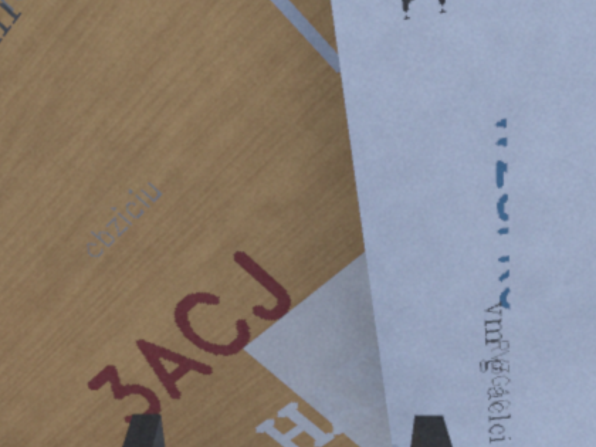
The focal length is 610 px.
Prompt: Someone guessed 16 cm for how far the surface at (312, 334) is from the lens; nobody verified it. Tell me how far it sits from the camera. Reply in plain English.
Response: Estimated at 15.9 cm.

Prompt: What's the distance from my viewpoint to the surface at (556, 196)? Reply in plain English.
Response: About 11.4 cm from the camera.

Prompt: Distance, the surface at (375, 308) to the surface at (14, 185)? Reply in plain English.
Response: ~9 cm

